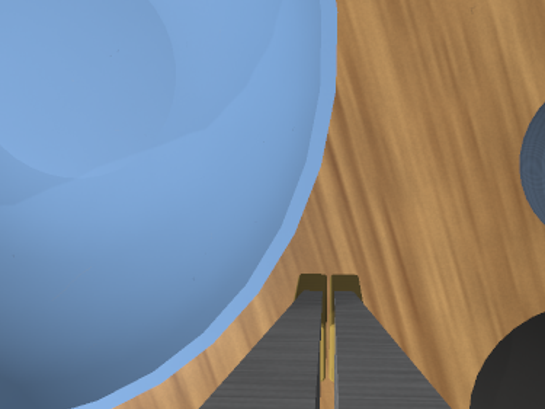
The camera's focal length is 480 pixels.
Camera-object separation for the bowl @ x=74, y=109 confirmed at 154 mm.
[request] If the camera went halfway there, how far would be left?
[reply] 77 mm
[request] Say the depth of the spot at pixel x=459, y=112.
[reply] 141 mm
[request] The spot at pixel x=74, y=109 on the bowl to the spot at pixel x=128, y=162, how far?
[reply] 23 mm
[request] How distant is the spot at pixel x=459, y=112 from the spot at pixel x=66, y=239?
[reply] 128 mm
